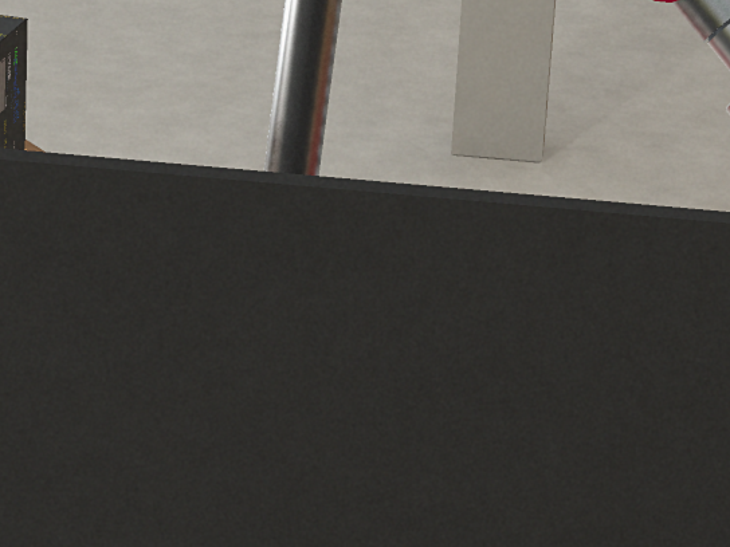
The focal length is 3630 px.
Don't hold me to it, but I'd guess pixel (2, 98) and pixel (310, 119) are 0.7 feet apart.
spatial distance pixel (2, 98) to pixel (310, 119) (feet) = 0.8
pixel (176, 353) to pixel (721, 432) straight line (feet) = 1.2
